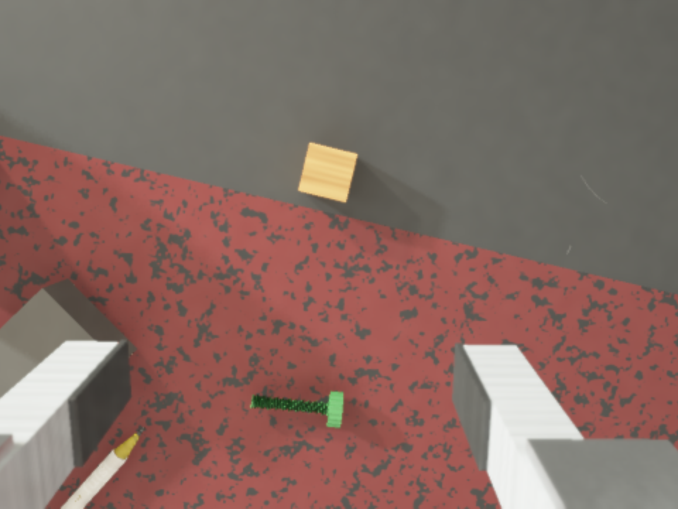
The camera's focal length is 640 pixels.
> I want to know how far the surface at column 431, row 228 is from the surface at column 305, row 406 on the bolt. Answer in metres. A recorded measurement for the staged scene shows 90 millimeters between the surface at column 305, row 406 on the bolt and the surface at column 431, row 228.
0.09 m
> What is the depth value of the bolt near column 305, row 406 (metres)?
0.266 m
